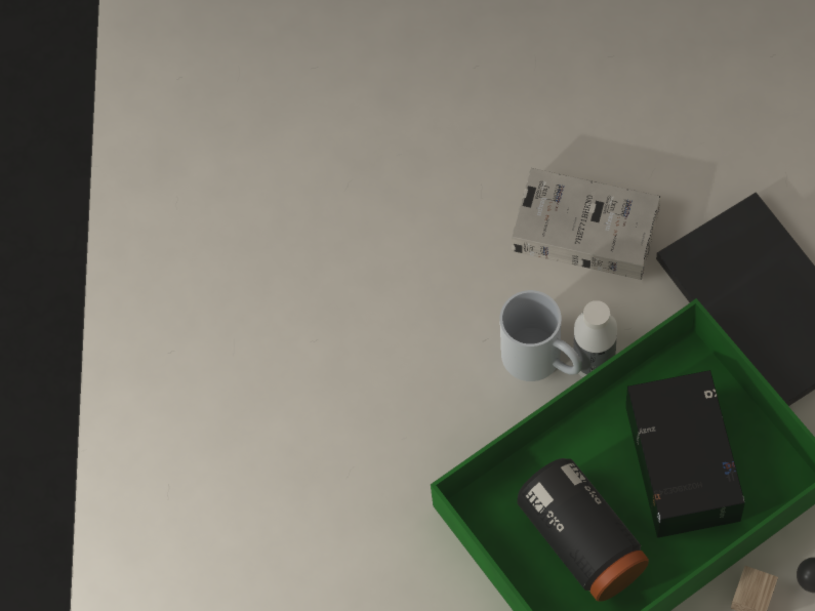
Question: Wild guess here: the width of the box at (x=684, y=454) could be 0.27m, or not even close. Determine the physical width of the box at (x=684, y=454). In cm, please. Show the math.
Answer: Depth ≈ 260.2 cm
Opposite edges: (640, 464), (729, 442)
Span in the image = √((729 − 640)² + (464 − 442)²) = 92 px
Focal length ≈ 2310 px
Real span = depth × span in the image / focal length = 260.2 × 92 / 2310 = 10.4 cm
